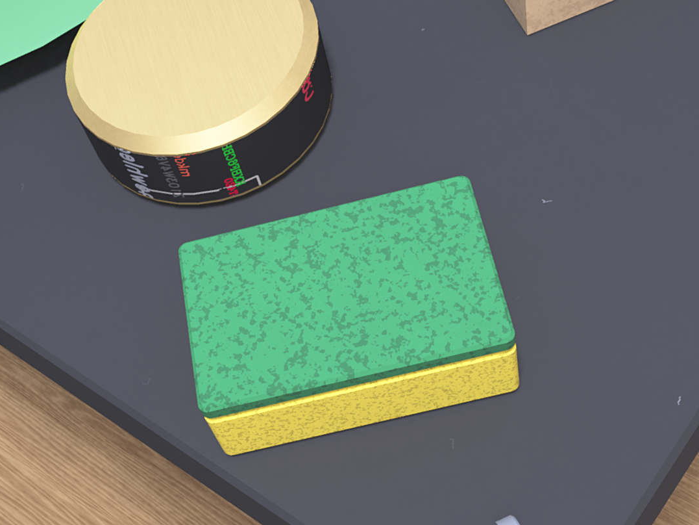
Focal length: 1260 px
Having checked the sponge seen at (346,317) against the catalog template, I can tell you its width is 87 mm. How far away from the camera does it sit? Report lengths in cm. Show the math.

Actual size ≈ 8.7 cm, as given
Opposite edges: (191, 354), (499, 280)
Apparent size = √((499 − 191)² + (354 − 280)²) = 317 px
Distance = focal length × actual size / apparent size = 1260 × 8.7 / 317 = 34.6 cm
